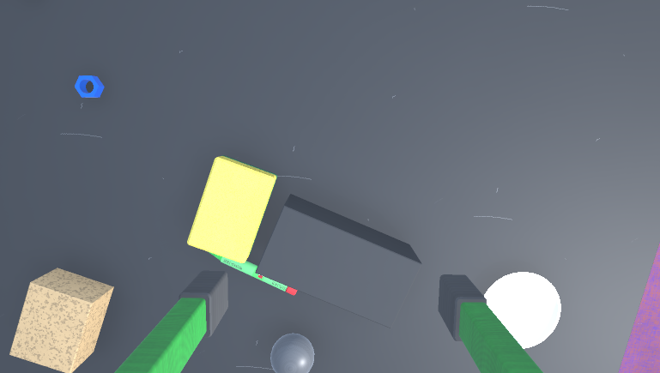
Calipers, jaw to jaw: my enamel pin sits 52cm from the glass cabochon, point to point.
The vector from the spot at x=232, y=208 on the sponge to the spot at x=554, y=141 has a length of 31cm.
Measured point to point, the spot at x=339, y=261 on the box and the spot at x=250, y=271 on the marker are 10cm apart.
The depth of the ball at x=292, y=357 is 39cm.
